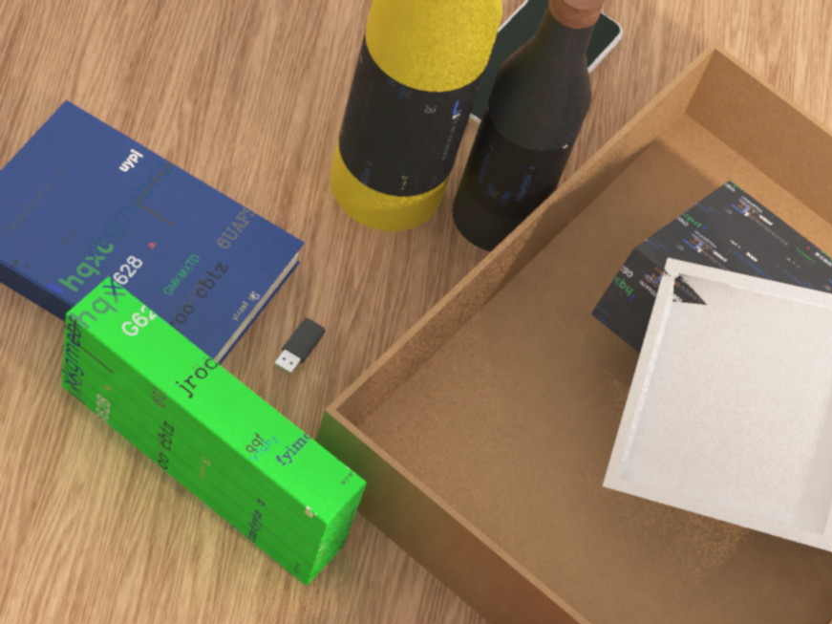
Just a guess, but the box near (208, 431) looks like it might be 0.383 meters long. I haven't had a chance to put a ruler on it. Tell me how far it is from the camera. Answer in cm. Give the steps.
Physical size ≈ 20.6 cm
Endpoints: (66, 313), (345, 541)
Apparent size = √((345 − 66)² + (541 − 313)²) = 360 px
Focal length ≈ 2060 px
Distance from the camera = focal length × physical size / apparent size = 2060 × 20.6 / 360 = 117.9 cm
